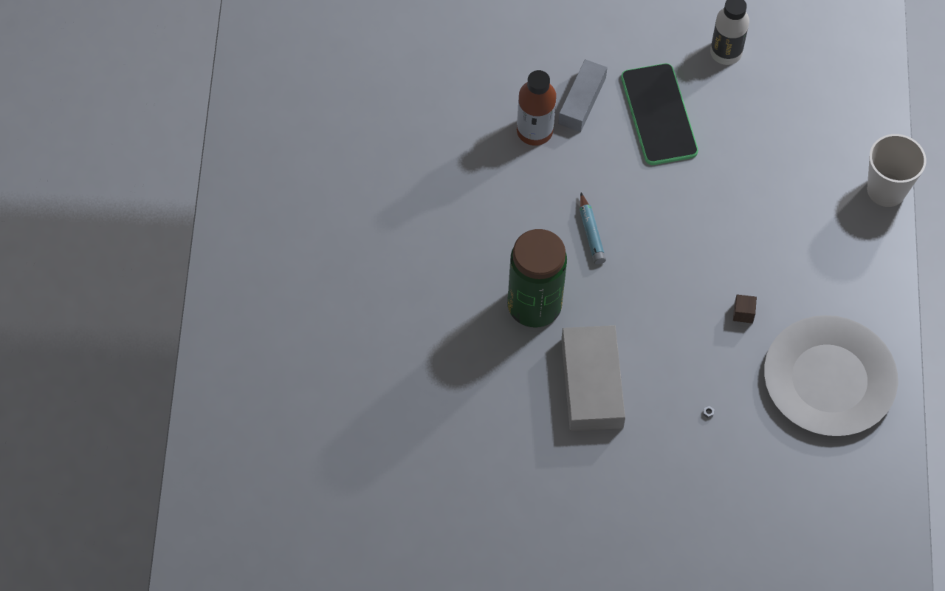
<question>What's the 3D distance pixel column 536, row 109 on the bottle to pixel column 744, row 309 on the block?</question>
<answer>The direct distance between pixel column 536, row 109 on the bottle and pixel column 744, row 309 on the block works out to 1.3 feet.</answer>
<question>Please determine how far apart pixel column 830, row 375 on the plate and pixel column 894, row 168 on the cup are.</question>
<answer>The distance from pixel column 830, row 375 on the plate to pixel column 894, row 168 on the cup is 1.1 feet.</answer>
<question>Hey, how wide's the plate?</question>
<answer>Edge to edge, the plate spans 0.6 feet.</answer>
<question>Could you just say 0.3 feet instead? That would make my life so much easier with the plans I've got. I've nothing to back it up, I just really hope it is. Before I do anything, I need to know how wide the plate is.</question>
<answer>In reality, the plate is 0.6 feet wide.</answer>
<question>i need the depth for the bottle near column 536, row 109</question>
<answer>The camera is separated from the bottle near column 536, row 109 by 9.9 feet.</answer>
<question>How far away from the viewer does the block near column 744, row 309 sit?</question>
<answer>Seen from the camera, the block near column 744, row 309 lies at a depth of 9.7 feet.</answer>
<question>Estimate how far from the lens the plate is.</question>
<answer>The range from the camera to the plate is 9.6 feet.</answer>
